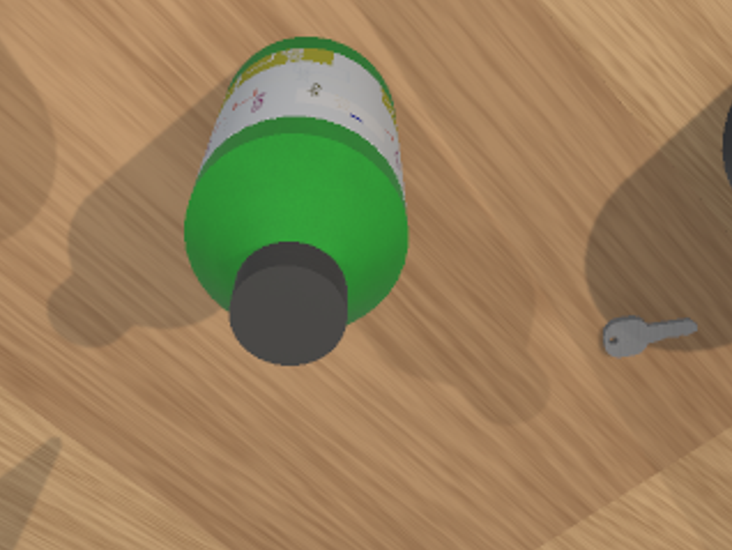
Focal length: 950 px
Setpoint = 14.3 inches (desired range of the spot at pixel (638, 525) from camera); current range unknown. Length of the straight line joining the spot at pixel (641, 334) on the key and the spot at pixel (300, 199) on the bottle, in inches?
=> 8.3 inches
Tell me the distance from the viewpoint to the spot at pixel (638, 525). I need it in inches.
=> 18.5 inches
